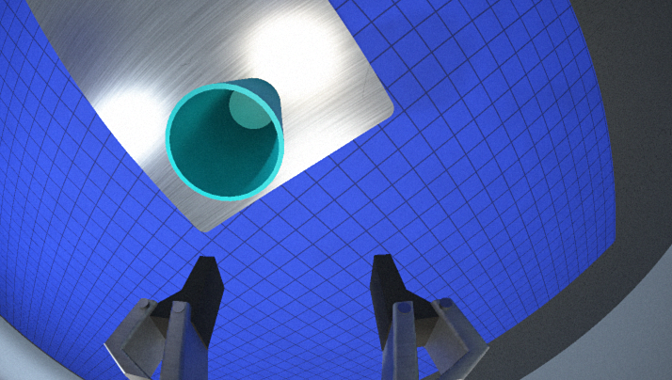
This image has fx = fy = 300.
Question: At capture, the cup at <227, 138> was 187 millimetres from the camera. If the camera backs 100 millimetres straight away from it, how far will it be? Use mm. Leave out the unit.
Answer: 287

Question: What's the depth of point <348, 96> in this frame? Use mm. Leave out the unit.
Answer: 214

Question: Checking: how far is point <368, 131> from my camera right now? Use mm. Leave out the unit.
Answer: 230

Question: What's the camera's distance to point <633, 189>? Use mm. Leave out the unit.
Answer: 1223

